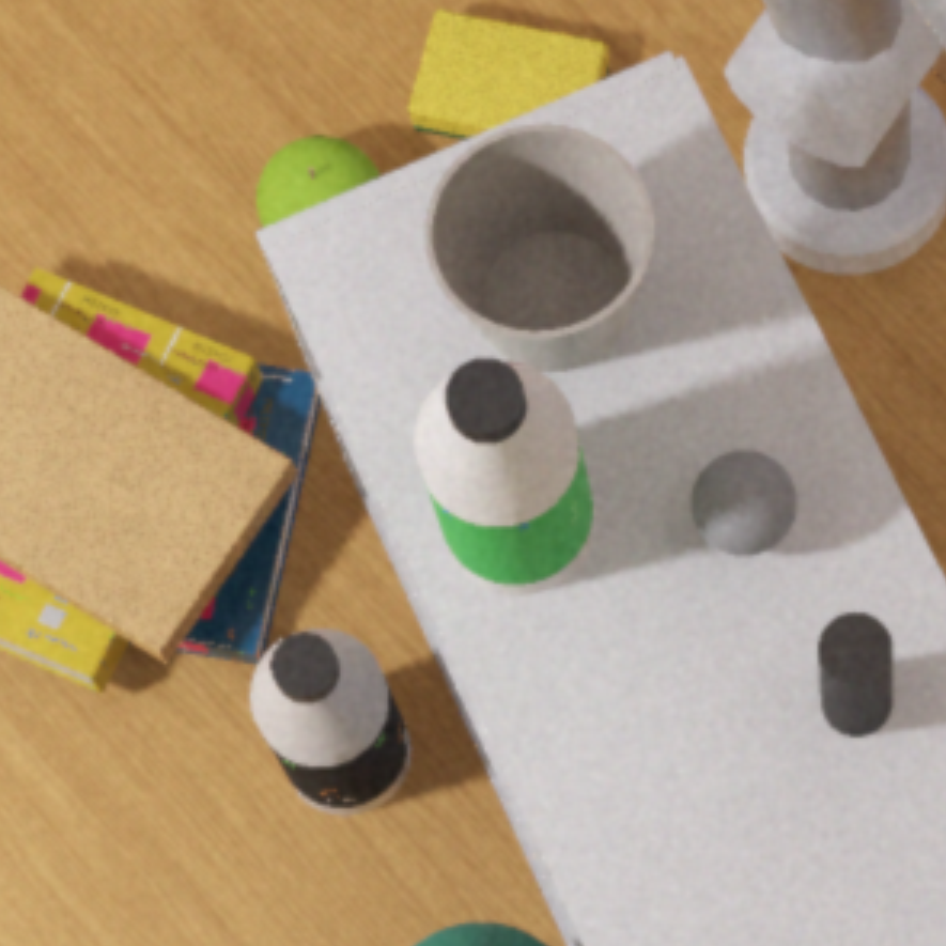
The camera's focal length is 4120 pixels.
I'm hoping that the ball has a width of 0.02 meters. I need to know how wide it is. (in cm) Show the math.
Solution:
Distance ≈ 164.0 cm
Edges: (707, 540), (781, 465)
Size in the image = sqrt((781 - 707)^2 + (540 - 465)^2) = 105 px
Actual size = distance * size in the image / focal length = 164.0 * 105 / 4120 = 4.2 cm
